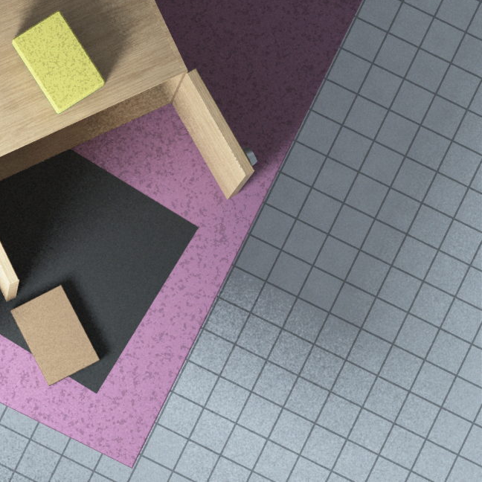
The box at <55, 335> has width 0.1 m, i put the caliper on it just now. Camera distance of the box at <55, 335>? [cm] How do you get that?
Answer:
Actual span ≈ 10.0 cm, as given
Endpoints: (30, 348), (79, 322)
Apparent span = √((79 − 30)² + (348 − 322)²) = 55 px
Focal length ≈ 3130 px
Distance = focal length × actual span / apparent span = 3130 × 10.0 / 55 = 569.1 cm
